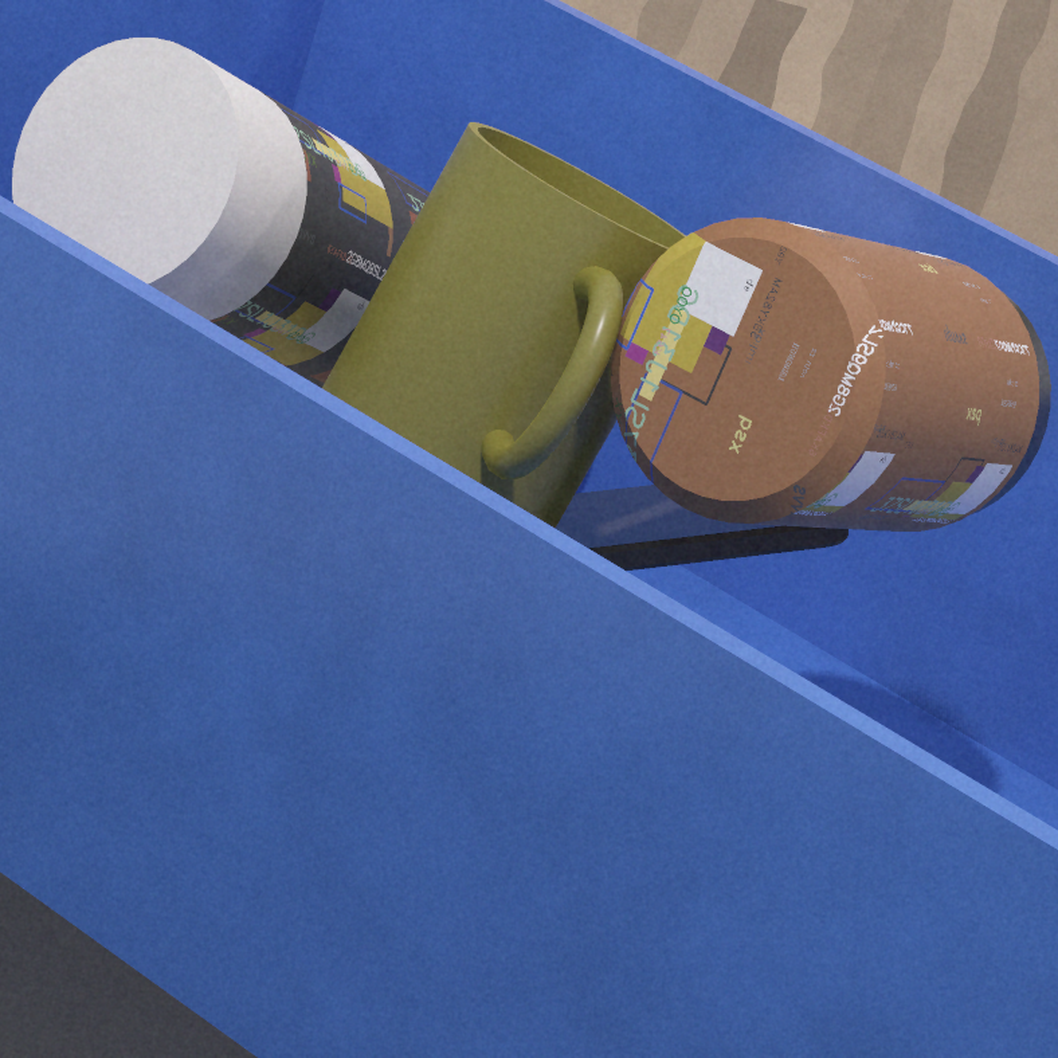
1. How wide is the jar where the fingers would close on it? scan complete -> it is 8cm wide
8cm
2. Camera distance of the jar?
94cm
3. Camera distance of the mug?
99cm
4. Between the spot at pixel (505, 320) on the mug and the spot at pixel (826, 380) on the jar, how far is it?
10cm
